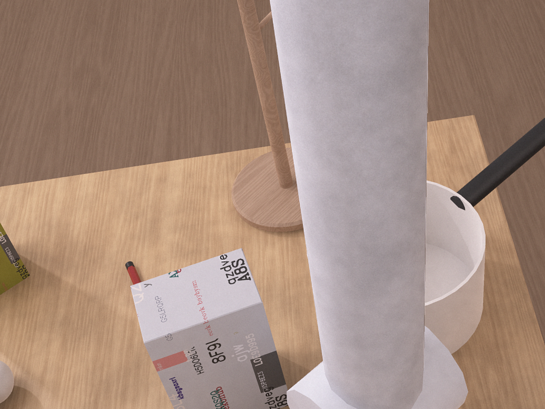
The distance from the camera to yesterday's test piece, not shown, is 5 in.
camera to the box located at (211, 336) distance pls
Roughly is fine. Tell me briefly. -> Maybe 29 in.
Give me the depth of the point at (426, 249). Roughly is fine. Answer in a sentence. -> That's 37 in.
